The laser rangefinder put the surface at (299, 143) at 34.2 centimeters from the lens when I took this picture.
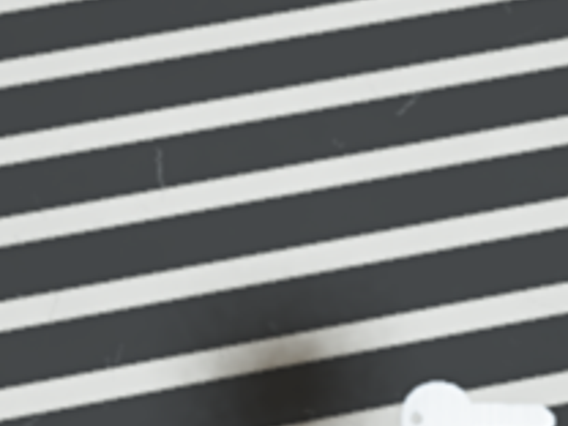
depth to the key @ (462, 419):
30.1 centimeters
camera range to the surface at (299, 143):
34.2 centimeters
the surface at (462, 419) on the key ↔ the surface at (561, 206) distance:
8.7 centimeters
